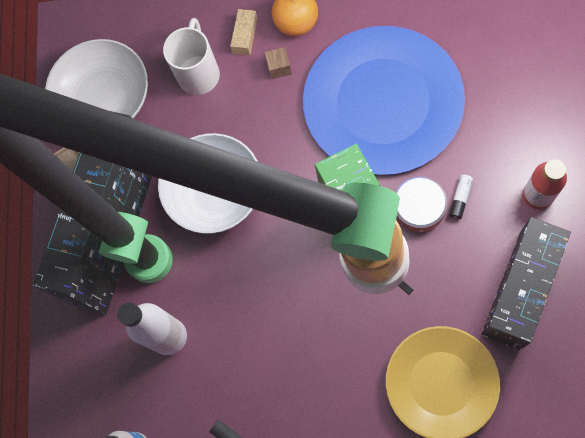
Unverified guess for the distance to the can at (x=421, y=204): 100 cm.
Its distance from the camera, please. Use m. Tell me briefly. The range from the camera to the can at (x=421, y=204) is 1.322 meters.
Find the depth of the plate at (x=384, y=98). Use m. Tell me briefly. Seen from the camera, the plate at (x=384, y=98) lies at a depth of 1.409 meters.
